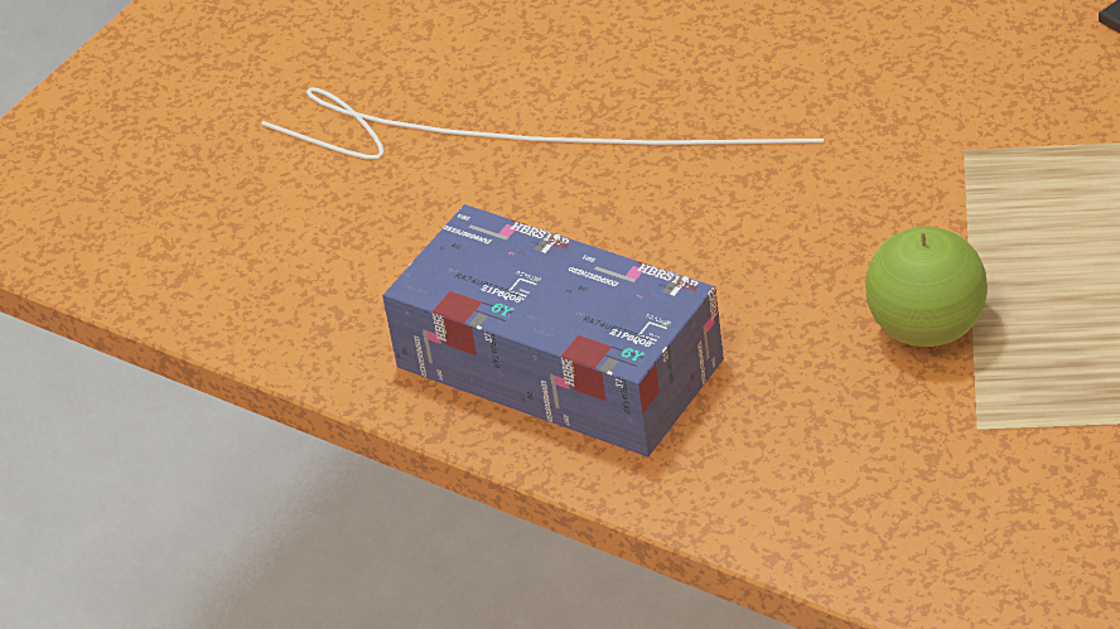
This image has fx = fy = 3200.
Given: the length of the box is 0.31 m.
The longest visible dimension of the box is 0.31 m.
